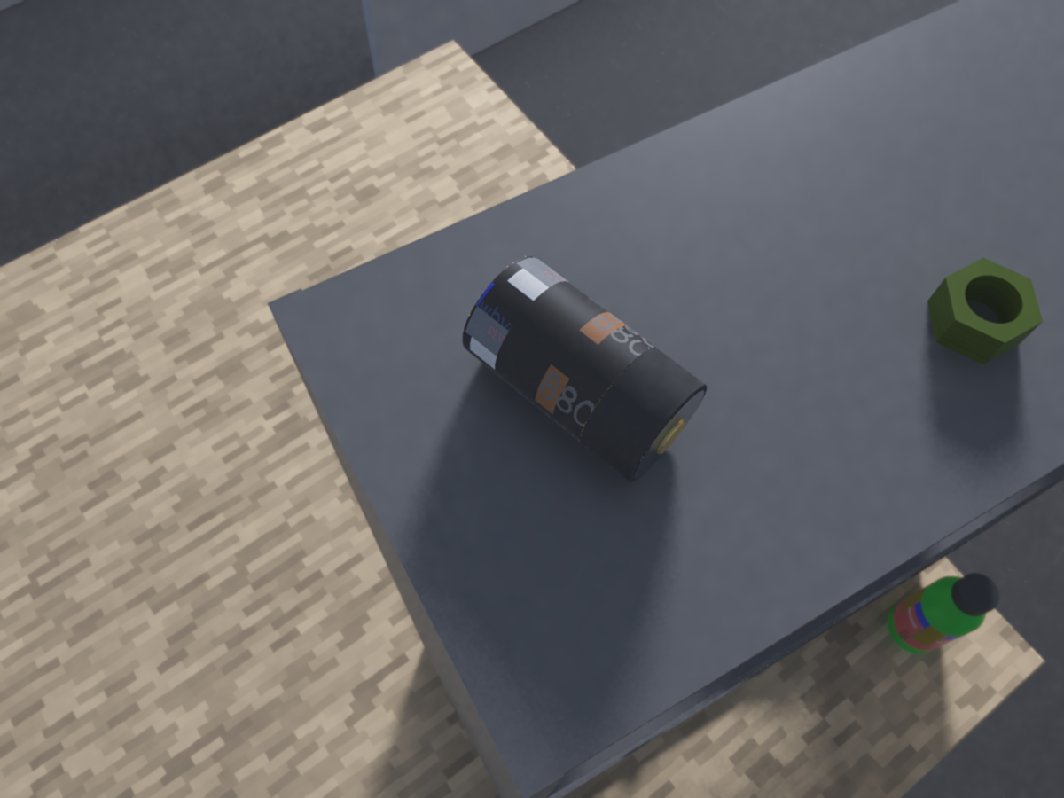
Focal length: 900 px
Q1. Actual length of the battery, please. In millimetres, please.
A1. 64 mm

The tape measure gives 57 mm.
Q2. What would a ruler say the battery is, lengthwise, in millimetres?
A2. 57 mm

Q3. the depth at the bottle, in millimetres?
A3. 613 mm

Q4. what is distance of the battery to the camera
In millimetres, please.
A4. 206 mm

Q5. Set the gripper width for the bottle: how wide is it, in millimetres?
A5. 40 mm

